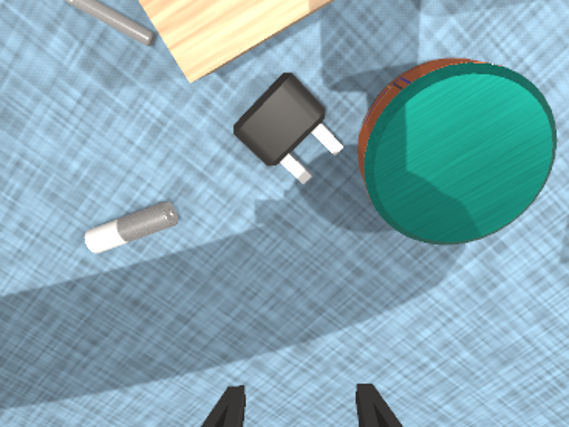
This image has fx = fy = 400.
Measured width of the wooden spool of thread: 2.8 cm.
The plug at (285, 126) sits 18.8 cm from the camera.
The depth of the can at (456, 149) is 17 cm.
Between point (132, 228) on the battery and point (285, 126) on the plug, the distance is 10.1 cm.
